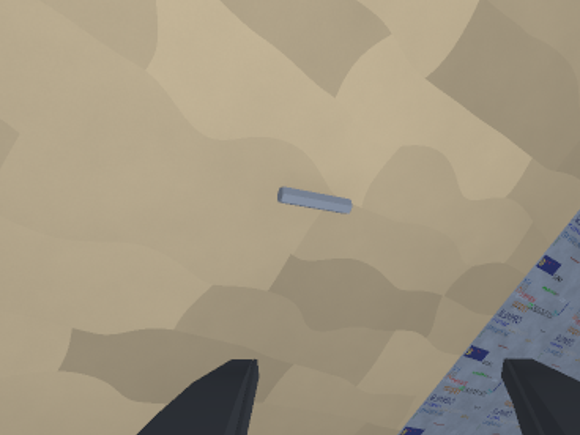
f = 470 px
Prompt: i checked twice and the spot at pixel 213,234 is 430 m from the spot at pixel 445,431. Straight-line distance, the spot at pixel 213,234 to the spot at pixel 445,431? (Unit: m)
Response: About 1.73 m, going by the photo. Is 430 m a typo?

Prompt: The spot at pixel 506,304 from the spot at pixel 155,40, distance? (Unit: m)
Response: Roughly 1.47 m.

